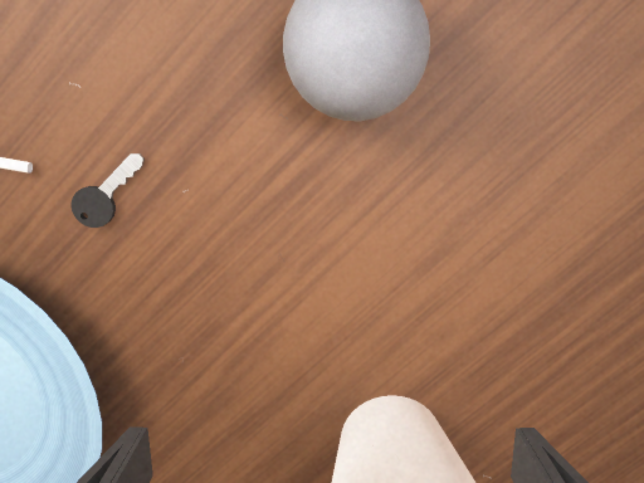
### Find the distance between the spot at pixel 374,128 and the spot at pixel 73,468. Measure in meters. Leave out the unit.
0.262

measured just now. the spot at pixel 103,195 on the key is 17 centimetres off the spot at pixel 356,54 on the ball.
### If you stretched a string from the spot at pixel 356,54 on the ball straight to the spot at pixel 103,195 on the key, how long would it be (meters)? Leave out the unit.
0.17

